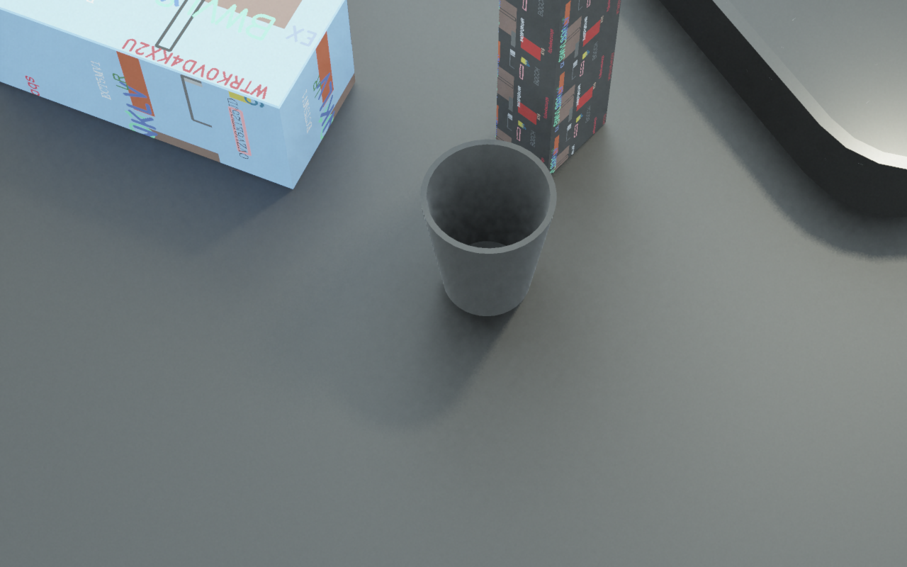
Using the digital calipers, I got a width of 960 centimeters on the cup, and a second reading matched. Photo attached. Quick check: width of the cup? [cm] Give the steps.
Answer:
960 centimeters can't be right, so I'll go by the picture.
Depth ≈ 75.8 cm
Opposite edges: (420, 205), (543, 245)
Size in the image = √((543 - 420)² + (245 - 205)²) = 129 px
Focal length ≈ 1600 px
Real size = depth · size in the image / focal length = 75.8 · 129 / 1600 = 6.1 cm
